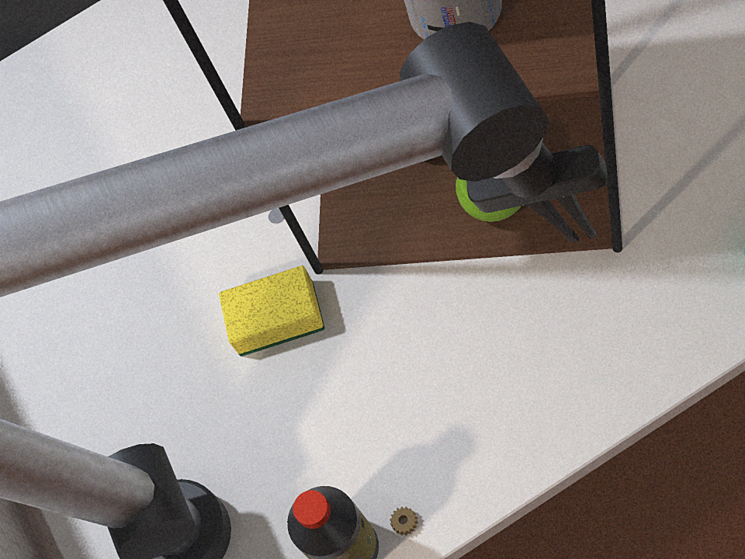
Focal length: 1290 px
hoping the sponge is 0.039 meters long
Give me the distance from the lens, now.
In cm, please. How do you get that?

True span ≈ 9.7 cm
Endpoints: (225, 325), (316, 296)
Span in the image = √((316 - 225)² + (325 - 296)²) = 96 px
Depth = focal length × true span / span in the image = 1290 × 9.7 / 96 = 130.3 cm
